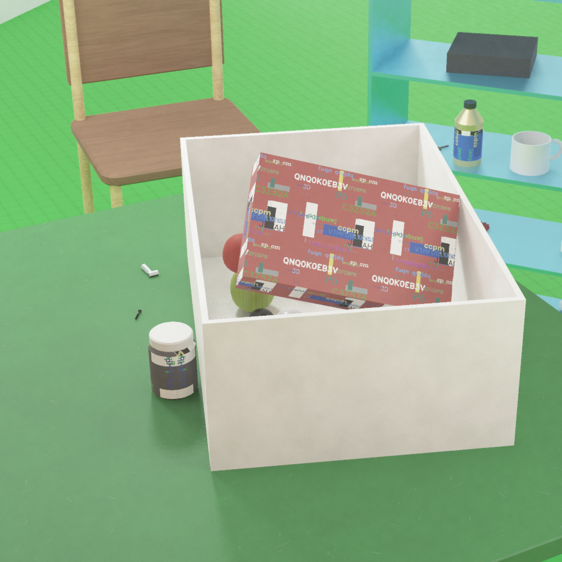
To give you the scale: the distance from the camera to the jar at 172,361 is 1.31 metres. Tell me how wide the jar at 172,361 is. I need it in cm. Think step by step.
Depth ≈ 131.0 cm (as stated)
Opposite edges: (149, 362), (196, 359)
Apparent span = sqrt((196 - 149)^2 + (362 - 359)^2) = 47 px
Focal length ≈ 1280 px
Actual span = depth * apparent span / focal length = 131.0 * 47 / 1280 = 4.8 cm
